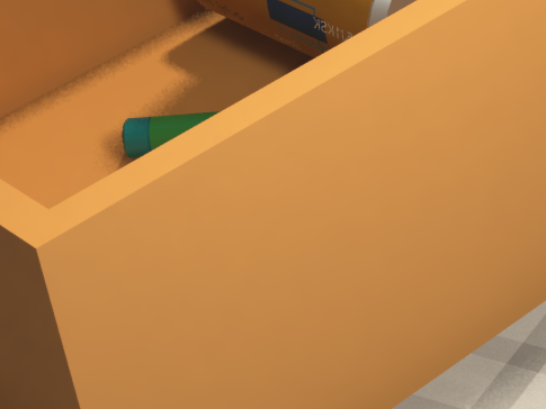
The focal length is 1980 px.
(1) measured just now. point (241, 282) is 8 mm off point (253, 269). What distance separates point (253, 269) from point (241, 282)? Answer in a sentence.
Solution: From point (253, 269) to point (241, 282) it is 8 mm.
